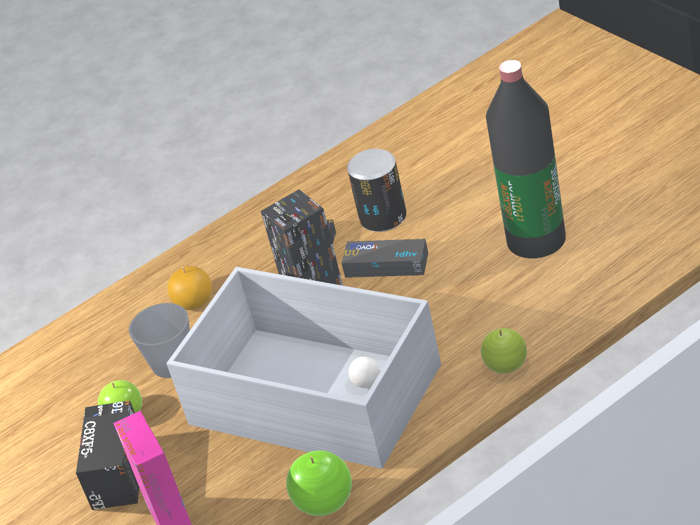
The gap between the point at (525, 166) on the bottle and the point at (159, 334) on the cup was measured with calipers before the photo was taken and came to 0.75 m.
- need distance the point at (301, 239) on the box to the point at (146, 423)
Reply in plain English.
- Straight line: 0.49 m.
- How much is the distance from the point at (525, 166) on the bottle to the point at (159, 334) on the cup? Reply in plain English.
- That's given as 0.75 m.
